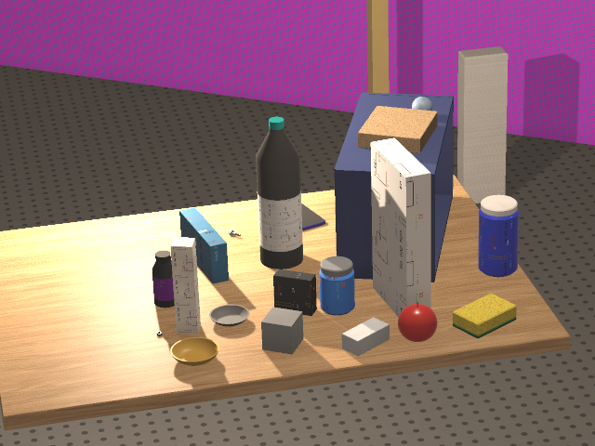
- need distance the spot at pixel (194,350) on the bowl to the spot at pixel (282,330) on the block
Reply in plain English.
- approx 0.17 m
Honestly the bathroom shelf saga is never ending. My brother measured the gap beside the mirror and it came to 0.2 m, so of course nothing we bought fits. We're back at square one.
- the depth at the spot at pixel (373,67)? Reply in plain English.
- The spot at pixel (373,67) sits about 5.94 m away.
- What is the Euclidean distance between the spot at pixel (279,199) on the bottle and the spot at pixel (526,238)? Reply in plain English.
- About 2.06 m, straight-line.
